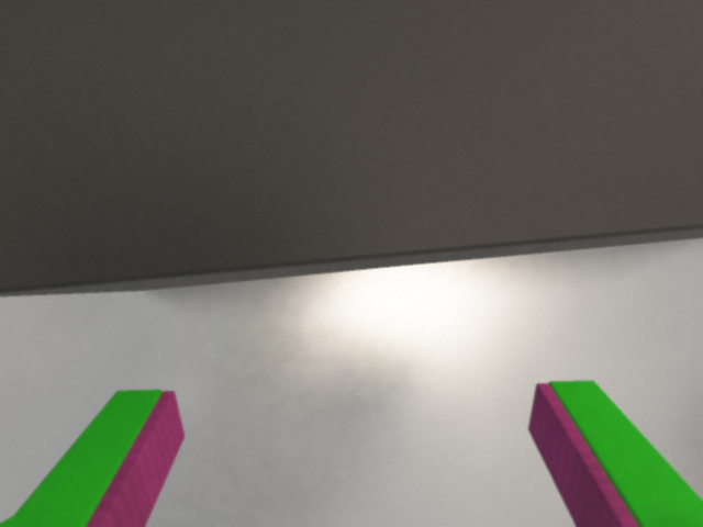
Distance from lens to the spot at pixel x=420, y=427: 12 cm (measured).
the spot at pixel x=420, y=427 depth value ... 12 cm
